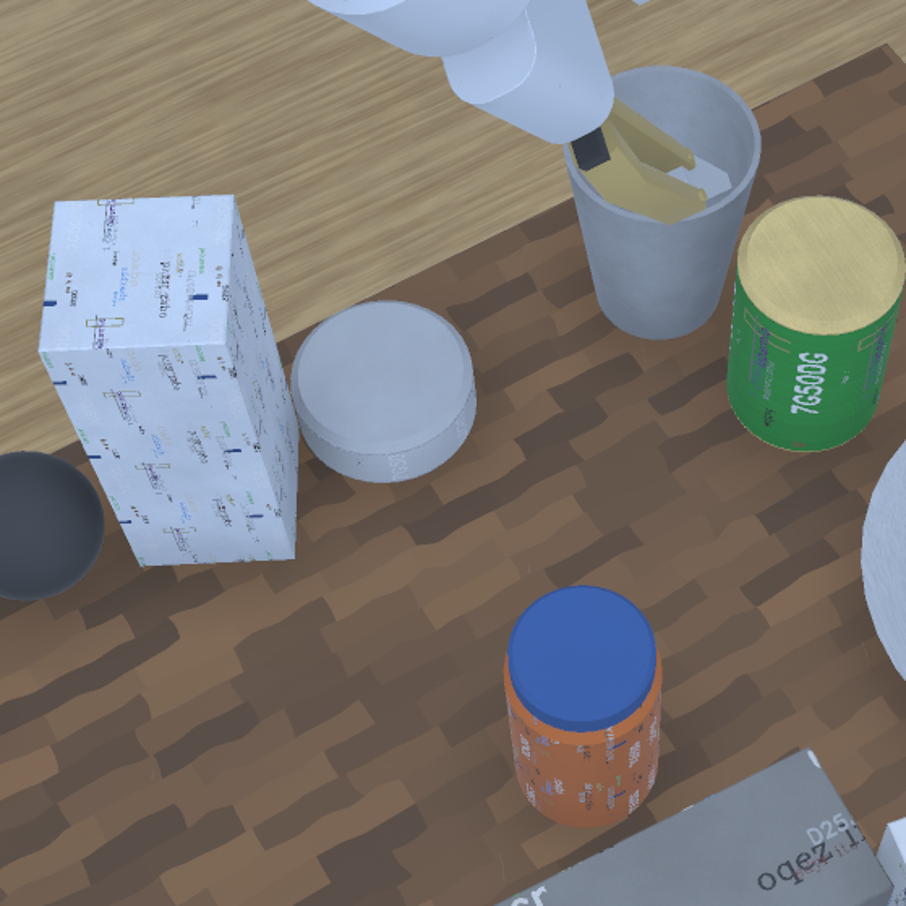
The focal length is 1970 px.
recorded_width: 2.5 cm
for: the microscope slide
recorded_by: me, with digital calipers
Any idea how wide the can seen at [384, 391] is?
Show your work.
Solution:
Distance from the camera ≈ 91.5 cm
Opposite edges: (295, 406), (473, 376)
Size in pixels = √((473 − 295)² + (406 − 376)²) = 181 px
True size = distance from the camera × size in pixels / focal length = 91.5 × 181 / 1970 = 8.4 cm
